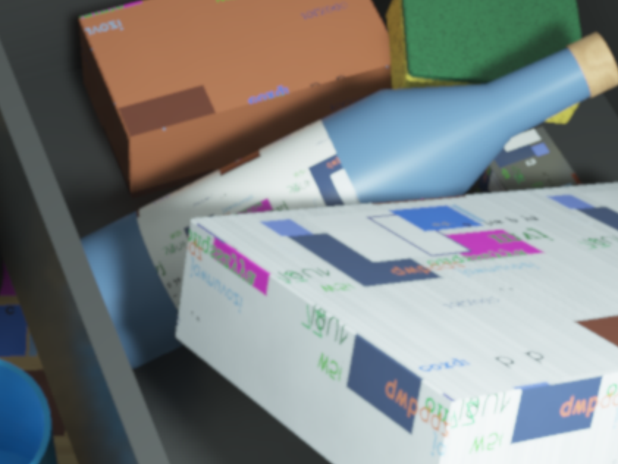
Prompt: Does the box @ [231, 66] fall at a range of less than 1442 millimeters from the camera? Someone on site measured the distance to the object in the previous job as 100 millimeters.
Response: yes

